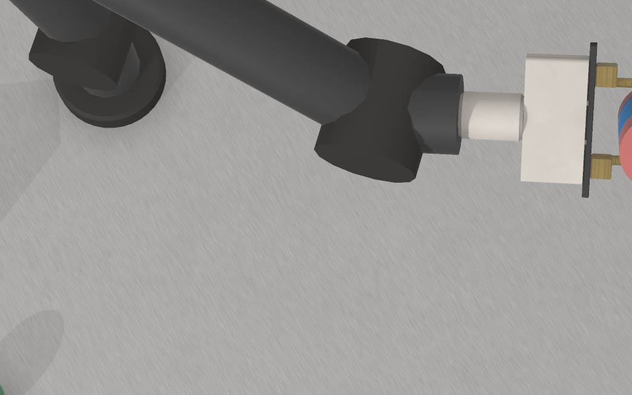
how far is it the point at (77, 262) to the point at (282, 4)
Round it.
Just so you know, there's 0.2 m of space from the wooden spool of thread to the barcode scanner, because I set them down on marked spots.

around 0.4 m

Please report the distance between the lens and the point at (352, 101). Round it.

around 1.2 m

